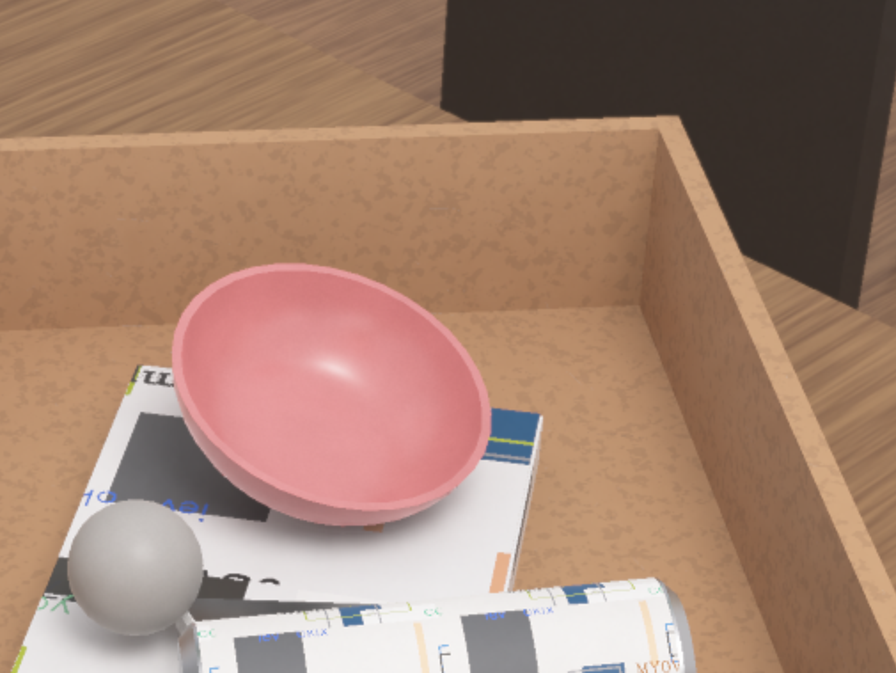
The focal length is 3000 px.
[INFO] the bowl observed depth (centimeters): 97
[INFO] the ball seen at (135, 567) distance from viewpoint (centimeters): 86
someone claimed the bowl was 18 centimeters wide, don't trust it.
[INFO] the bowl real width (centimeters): 10
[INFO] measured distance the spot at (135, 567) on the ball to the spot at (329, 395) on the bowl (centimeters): 14
